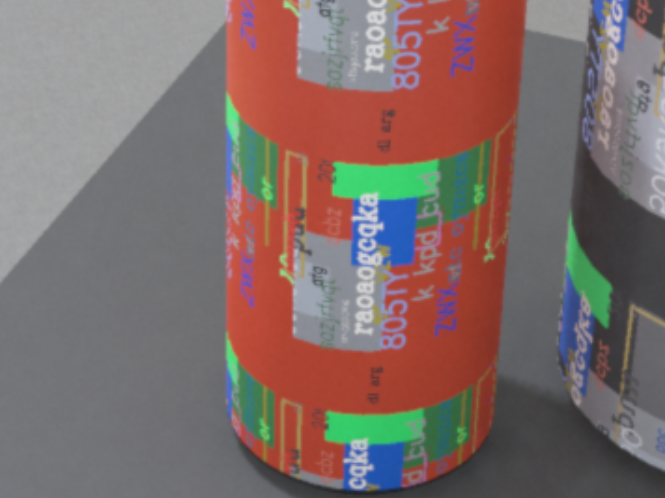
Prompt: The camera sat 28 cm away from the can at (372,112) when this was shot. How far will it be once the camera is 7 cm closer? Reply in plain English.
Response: That comes to 21 cm.

